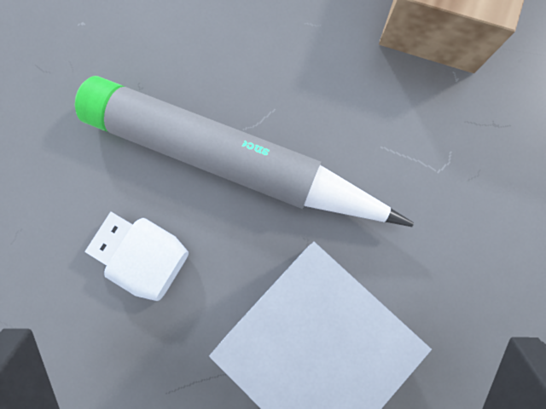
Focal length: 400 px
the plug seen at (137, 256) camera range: 11.7 centimetres
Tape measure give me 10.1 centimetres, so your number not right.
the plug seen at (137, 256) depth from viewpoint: 10.1 centimetres
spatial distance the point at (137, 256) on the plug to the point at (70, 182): 3.2 centimetres
